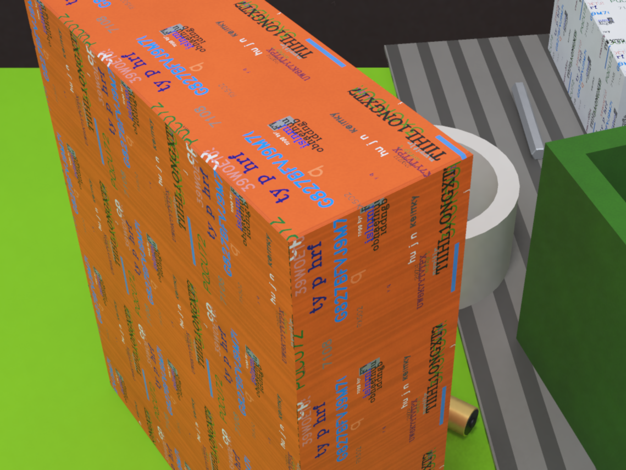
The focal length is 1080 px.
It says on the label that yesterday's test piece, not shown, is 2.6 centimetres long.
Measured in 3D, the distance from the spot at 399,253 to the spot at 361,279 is 1.3 centimetres.
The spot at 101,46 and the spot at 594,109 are 37.8 centimetres apart.
